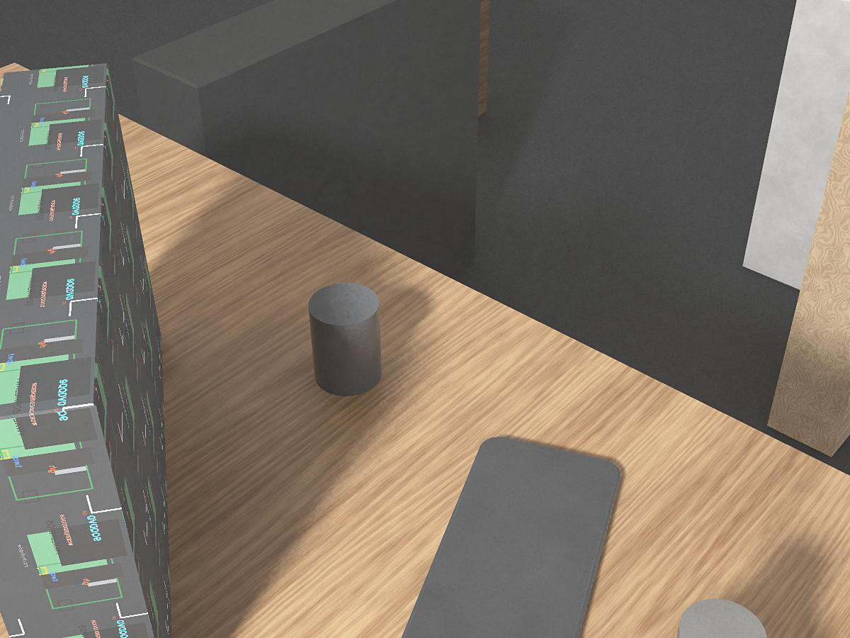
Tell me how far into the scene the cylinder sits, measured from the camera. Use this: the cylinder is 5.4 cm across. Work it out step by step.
Real size = 5.4 cm (from the question)
Edges: (311, 342), (379, 336)
Size in the image = √((379 - 311)² + (342 - 336)²) = 68 px
Focal length ≈ 1120 px
Distance = focal length × real size / size in the image = 1120 × 5.4 / 68 = 88.9 cm
